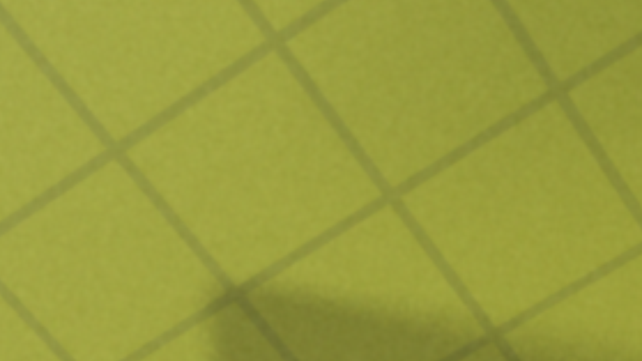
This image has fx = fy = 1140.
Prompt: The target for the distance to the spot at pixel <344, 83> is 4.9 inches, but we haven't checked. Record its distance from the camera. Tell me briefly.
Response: Depth: 5.4 inches.

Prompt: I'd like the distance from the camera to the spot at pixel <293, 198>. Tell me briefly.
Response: Somewhere near 5.7 inches.

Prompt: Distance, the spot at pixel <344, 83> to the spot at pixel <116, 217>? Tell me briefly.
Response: ~1.3 inches

